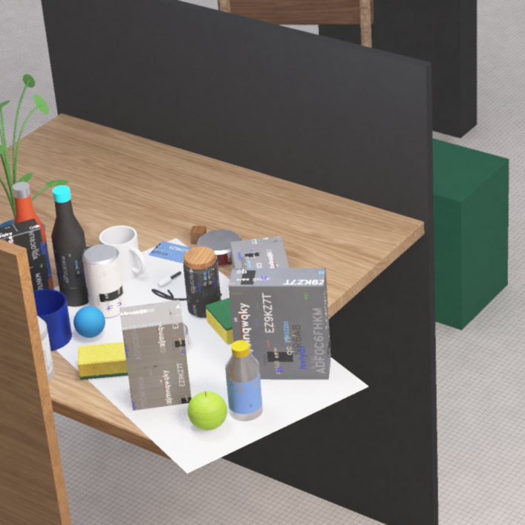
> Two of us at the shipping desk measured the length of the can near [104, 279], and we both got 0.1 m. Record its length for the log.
0.1 m
